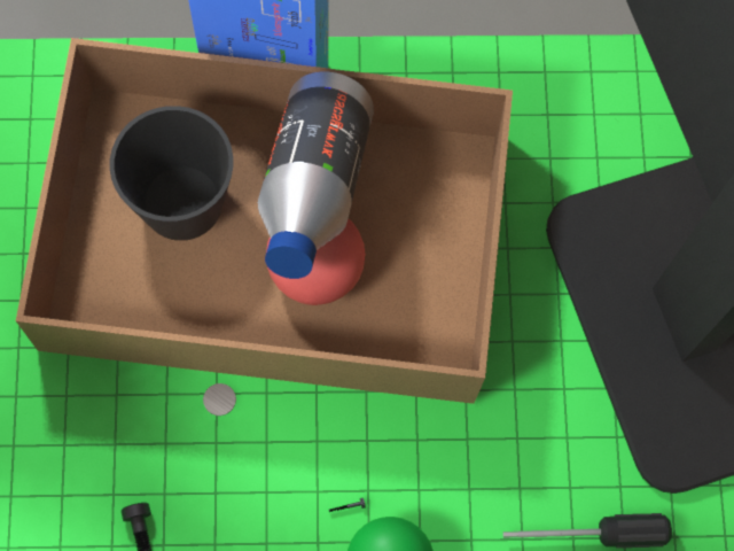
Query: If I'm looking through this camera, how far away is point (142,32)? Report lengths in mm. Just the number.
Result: 1971
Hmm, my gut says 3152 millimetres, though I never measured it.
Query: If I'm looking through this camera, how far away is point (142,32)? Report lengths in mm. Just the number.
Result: 1971
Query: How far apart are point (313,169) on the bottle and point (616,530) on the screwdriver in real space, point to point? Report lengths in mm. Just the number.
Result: 306
